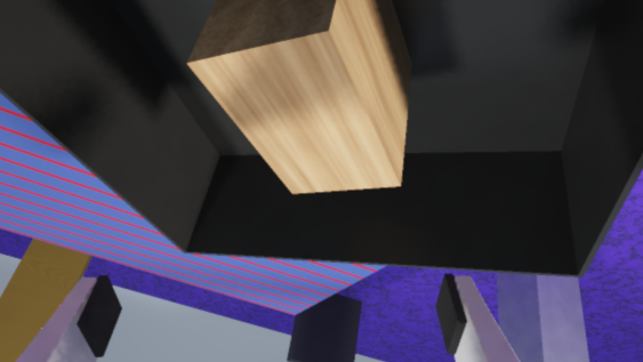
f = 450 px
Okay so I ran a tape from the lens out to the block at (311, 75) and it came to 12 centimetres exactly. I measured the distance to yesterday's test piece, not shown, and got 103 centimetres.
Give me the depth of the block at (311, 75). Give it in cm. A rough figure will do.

12 centimetres

